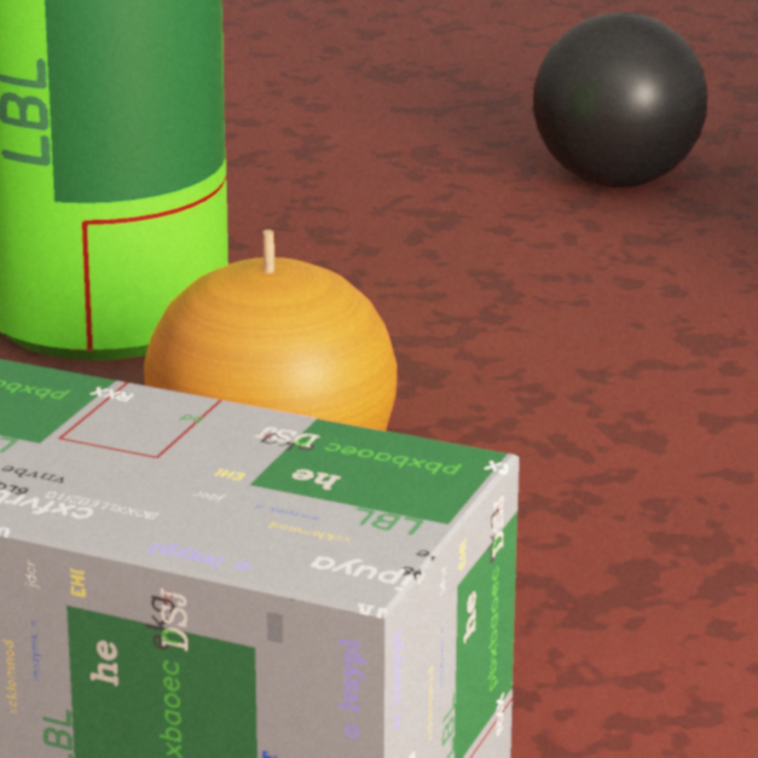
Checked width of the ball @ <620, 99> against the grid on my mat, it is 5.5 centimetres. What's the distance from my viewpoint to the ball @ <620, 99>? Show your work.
Actual size ≈ 5.5 cm (as stated)
Endpoints: (533, 99), (706, 99)
Size in the image = 706 − 533 = 173 px
Focal length ≈ 2570 px
Depth = focal length × actual size ÷ size in the image = 2570 × 5.5 ÷ 173 = 81.7 cm
